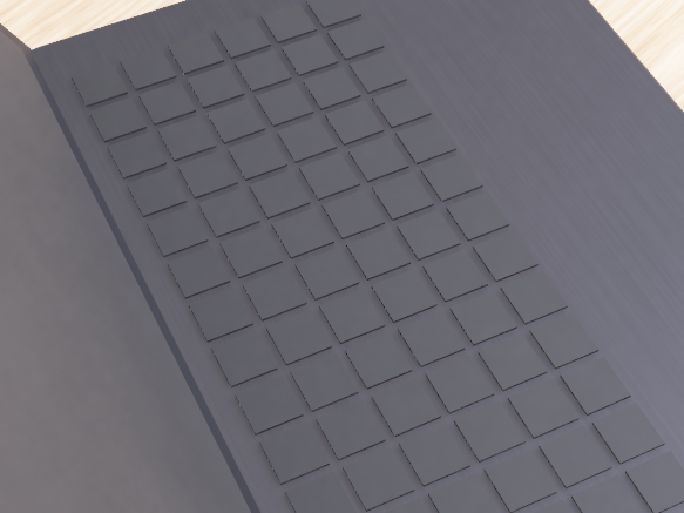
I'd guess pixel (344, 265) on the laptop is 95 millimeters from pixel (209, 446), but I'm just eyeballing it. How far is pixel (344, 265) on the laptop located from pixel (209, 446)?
approximately 88 millimeters
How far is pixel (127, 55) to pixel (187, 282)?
approximately 110 millimeters
